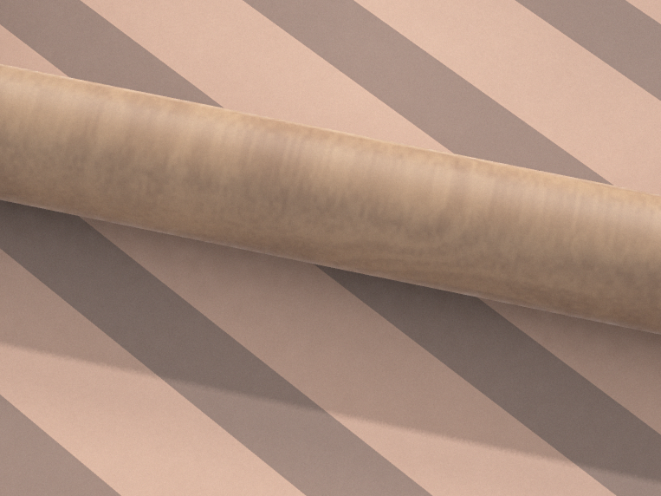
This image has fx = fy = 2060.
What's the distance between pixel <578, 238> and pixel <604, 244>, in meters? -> 0.005 m
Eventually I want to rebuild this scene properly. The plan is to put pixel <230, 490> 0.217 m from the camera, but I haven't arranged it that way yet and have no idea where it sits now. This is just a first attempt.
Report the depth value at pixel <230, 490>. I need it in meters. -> 0.367 m
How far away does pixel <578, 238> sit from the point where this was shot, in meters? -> 0.365 m
